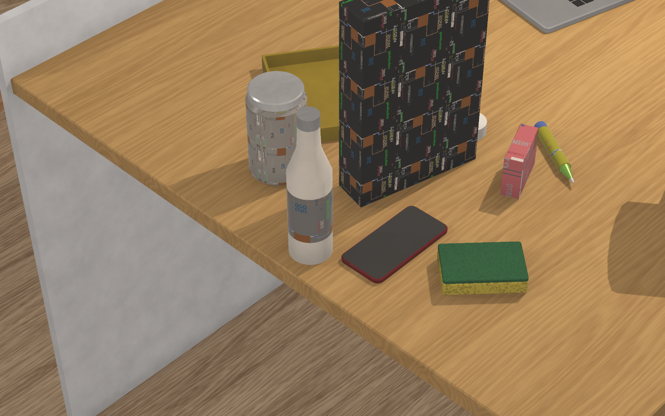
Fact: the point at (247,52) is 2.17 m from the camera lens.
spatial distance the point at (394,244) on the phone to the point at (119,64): 0.61 m
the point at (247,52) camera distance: 2.17 m
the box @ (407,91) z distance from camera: 1.8 m
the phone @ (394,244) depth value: 1.82 m
